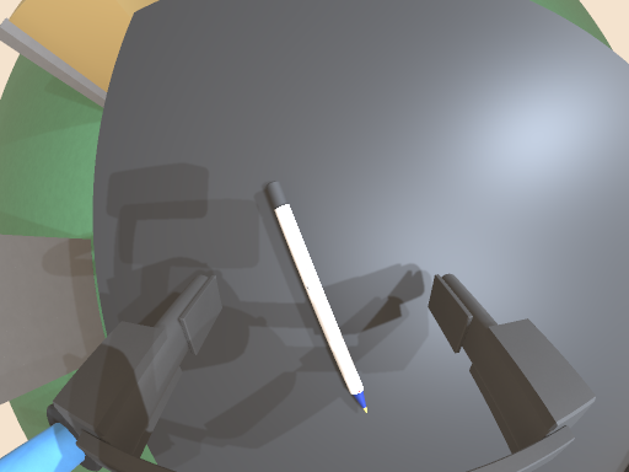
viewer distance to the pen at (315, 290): 132 millimeters
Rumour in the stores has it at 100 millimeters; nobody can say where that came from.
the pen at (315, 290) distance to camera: 132 millimeters
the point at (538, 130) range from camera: 140 millimeters
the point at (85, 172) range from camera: 1136 millimeters
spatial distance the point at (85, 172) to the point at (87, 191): 137 millimeters
